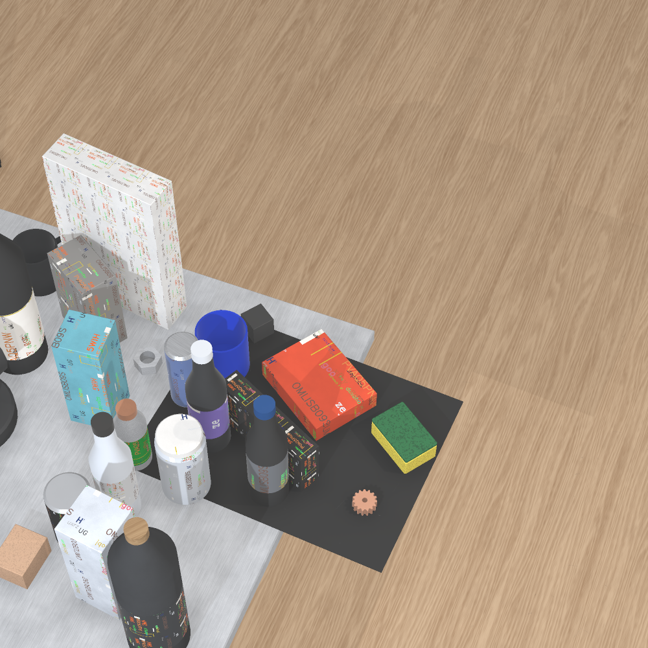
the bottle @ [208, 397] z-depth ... 199 cm.
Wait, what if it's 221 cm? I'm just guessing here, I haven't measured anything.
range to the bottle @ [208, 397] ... 199 cm.
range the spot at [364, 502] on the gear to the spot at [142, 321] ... 49 cm.
